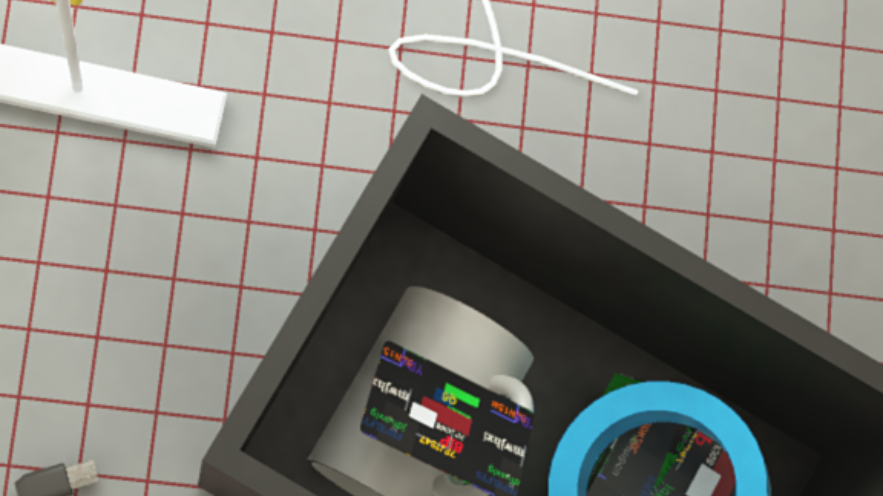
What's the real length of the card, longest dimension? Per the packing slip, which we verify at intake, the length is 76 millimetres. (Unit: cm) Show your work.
Real span ~ 7.6 cm (as stated)
There's nothing to calculate: the length is 7.6 cm.
